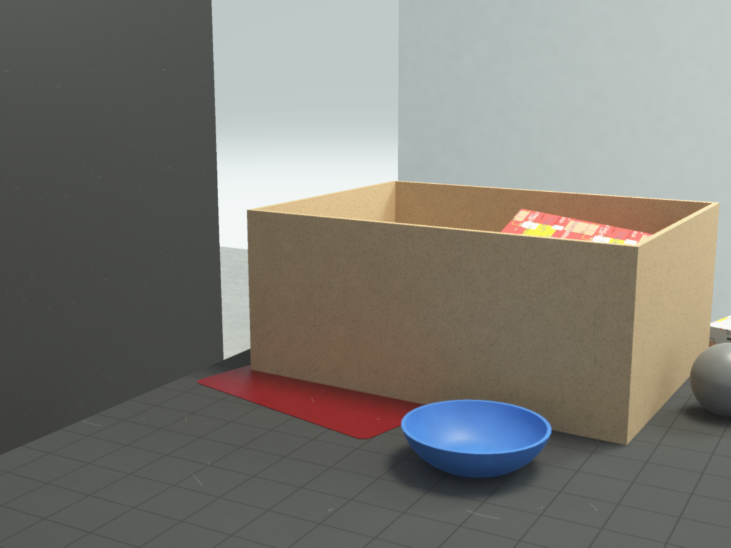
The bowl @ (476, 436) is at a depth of 32.1 inches.
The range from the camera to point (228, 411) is 35.3 inches.
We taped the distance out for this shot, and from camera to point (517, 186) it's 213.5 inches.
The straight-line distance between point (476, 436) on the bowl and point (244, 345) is 148.6 inches.
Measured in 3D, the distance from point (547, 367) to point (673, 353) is 6.4 inches.
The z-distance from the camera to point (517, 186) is 213.5 inches.
